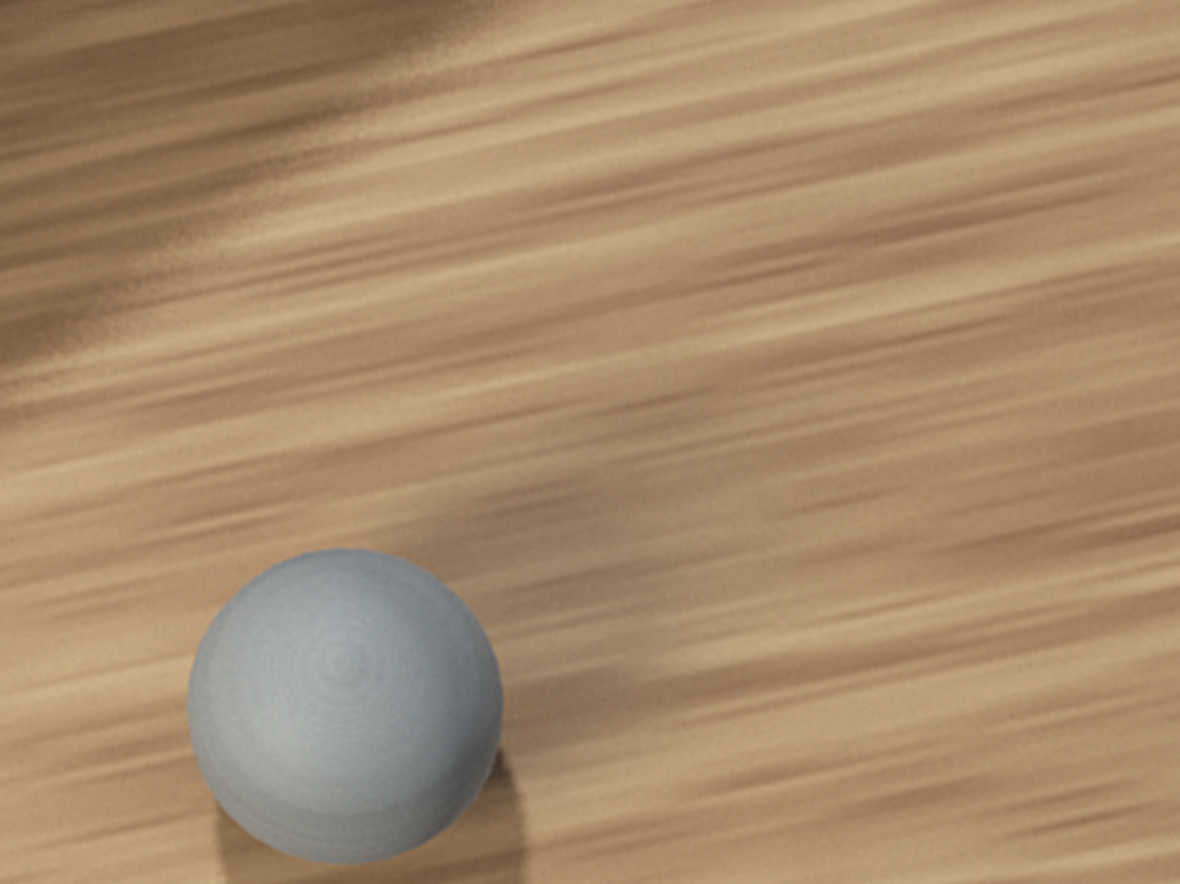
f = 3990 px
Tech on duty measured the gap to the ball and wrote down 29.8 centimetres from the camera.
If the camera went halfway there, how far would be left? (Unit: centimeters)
14.9 centimetres
